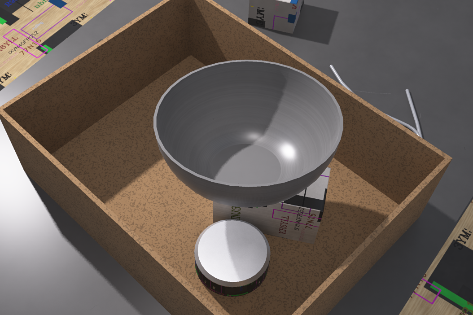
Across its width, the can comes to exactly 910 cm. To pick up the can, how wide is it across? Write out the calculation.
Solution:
910 cm can't be right, so I'll go by the picture.
Distance ≈ 66.6 cm
Edges: (194, 254), (269, 261)
Size in pixels = √((269 − 194)² + (261 − 254)²) = 75 px
Focal length ≈ 600 px
True size = distance × size in pixels ÷ focal length = 66.6 × 75 ÷ 600 = 8.3 cm
